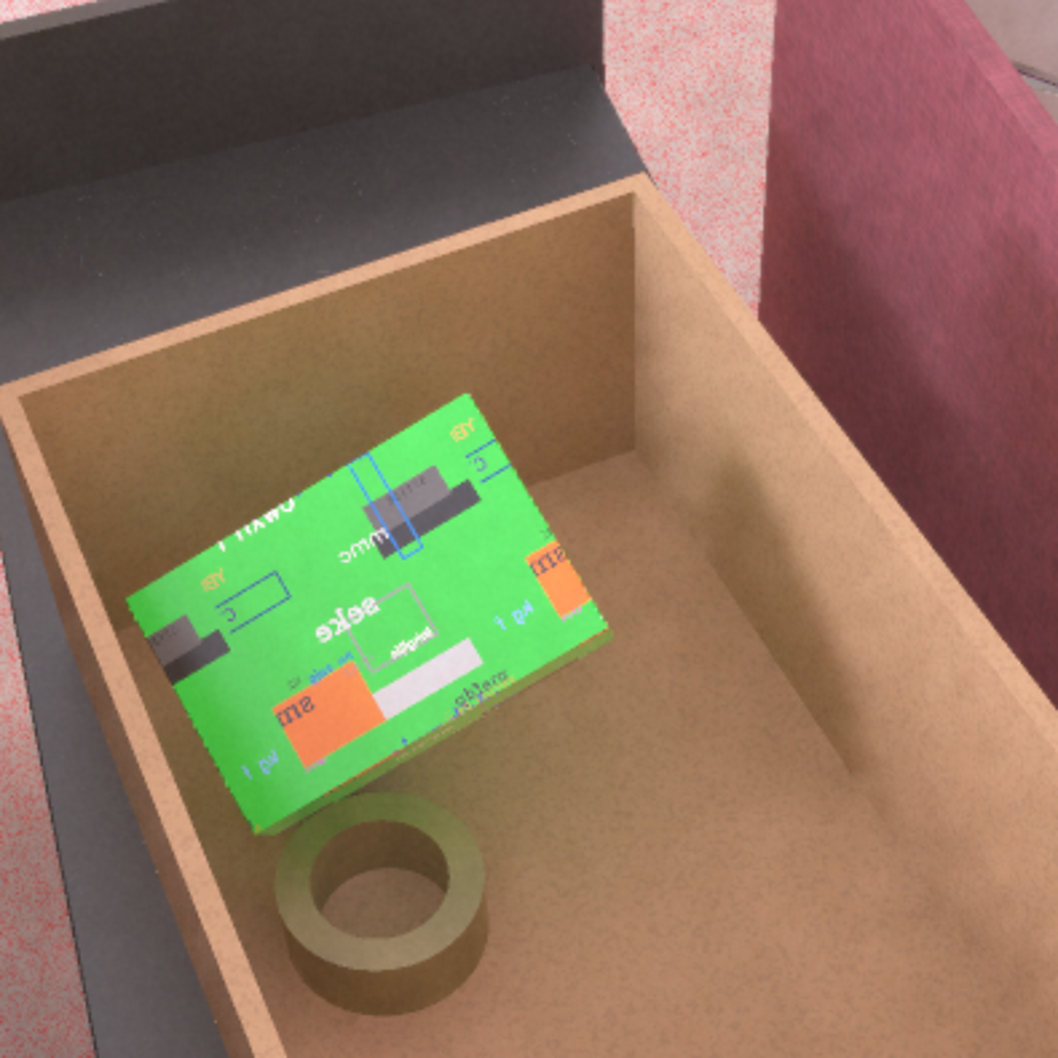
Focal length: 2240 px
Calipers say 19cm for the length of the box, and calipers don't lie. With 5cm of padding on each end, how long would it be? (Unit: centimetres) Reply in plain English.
Going by the figure you gave, it's 29cm.
